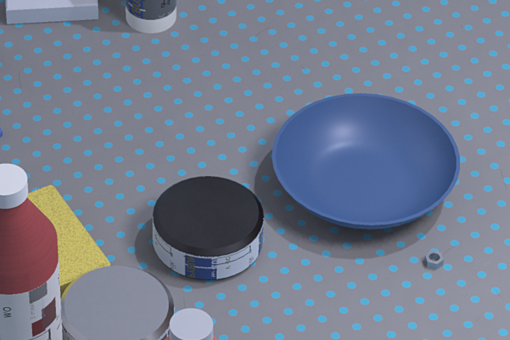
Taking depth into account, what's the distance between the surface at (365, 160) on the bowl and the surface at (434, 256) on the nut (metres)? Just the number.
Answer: 0.11
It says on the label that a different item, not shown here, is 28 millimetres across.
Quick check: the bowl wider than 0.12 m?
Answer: Yes
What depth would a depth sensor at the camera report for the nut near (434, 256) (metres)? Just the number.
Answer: 1.68
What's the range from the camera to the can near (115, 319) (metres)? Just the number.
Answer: 1.6
